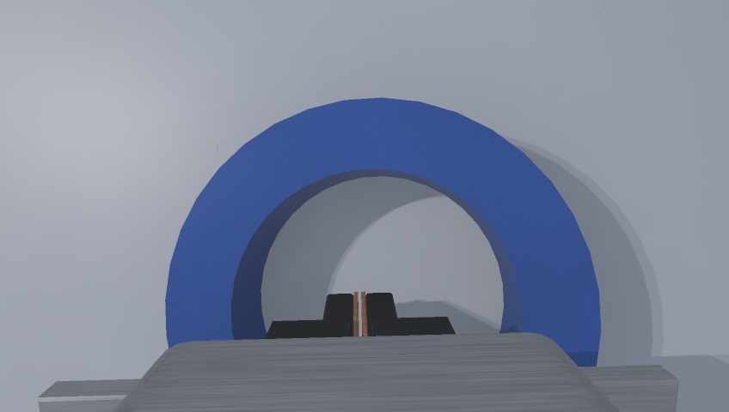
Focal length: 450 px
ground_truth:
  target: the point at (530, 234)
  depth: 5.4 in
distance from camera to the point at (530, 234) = 5.4 in
